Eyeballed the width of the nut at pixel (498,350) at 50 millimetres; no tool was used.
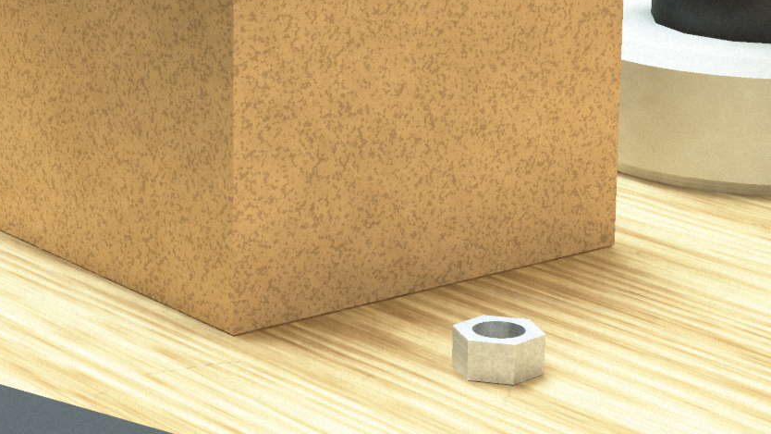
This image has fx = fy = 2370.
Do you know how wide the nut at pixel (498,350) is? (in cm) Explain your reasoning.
Distance ~ 46.7 cm
Endpoints: (452, 347), (545, 353)
Apparent span = sqrt((545 - 452)**2 + (353 - 347)**2) = 93 px
Physical span = distance * apparent span / focal length = 46.7 * 93 / 2370 = 1.8 cm
